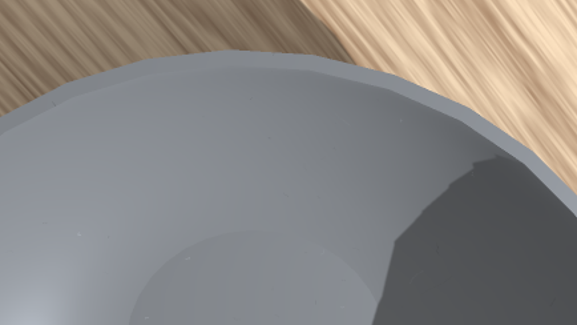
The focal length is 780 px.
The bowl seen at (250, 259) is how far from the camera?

about 8.5 inches

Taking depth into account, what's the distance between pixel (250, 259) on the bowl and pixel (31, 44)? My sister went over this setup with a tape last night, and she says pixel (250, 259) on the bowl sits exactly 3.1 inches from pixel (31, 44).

3.1 inches

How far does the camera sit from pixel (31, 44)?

about 7.8 inches

